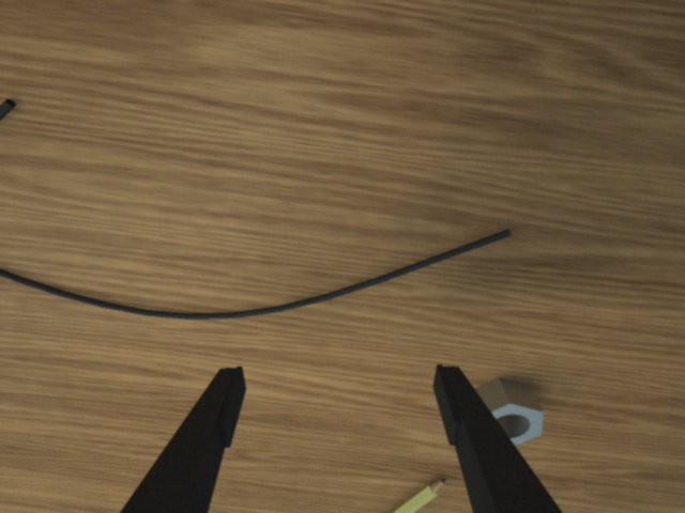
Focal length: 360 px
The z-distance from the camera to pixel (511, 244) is 15.1 cm.
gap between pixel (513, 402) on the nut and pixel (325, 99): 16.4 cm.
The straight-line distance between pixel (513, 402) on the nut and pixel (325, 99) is 16.4 cm.
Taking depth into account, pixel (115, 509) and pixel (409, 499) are 22.9 cm apart.
